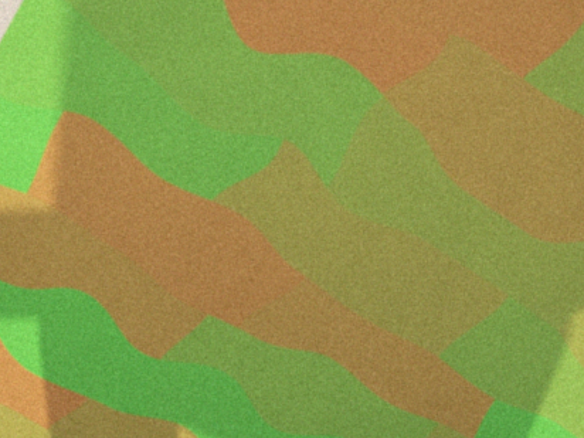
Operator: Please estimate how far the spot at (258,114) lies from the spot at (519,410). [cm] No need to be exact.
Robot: 7
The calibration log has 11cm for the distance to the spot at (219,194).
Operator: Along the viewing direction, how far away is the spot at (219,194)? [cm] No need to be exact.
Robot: 11
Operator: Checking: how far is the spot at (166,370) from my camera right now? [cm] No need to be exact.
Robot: 12
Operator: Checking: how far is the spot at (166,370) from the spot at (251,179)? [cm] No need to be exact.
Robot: 4
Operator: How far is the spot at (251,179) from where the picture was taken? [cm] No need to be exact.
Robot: 11
